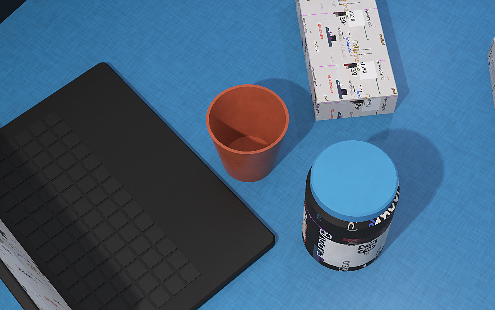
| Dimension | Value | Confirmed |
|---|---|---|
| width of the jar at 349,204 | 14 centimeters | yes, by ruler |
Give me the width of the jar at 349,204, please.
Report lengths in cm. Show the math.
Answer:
Physical size = 14.0 cm, as given
So the width is 14.0 cm.
